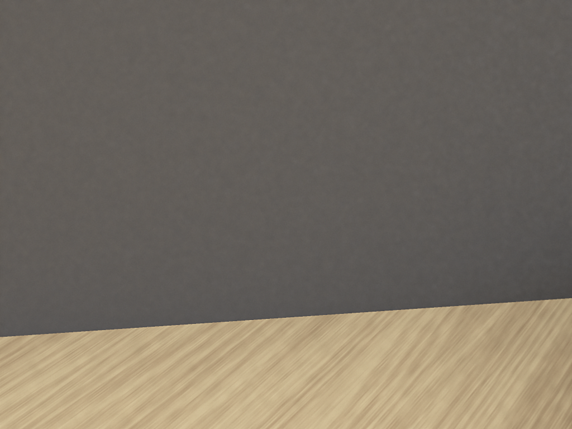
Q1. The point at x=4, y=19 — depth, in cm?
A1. 10.5 centimeters.

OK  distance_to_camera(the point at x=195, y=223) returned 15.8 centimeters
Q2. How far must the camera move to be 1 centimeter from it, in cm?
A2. 14.8 centimeters.

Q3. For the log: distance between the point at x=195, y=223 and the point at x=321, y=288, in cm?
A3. 6.3 centimeters.

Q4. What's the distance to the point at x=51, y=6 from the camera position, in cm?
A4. 10.3 centimeters.

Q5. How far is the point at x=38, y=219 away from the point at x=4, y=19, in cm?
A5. 6.5 centimeters.

